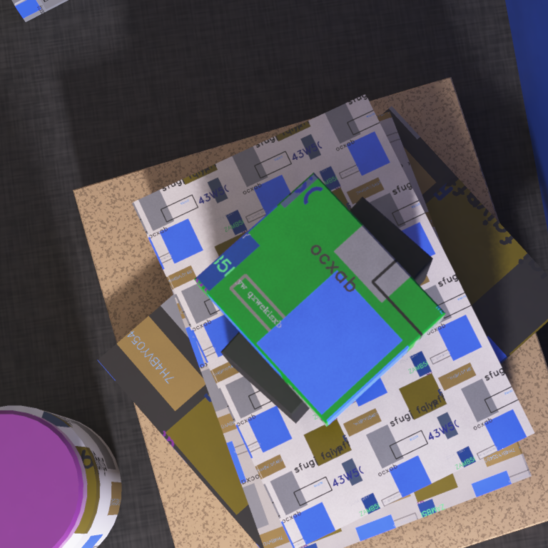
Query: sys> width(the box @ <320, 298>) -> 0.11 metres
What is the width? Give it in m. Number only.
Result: 0.11
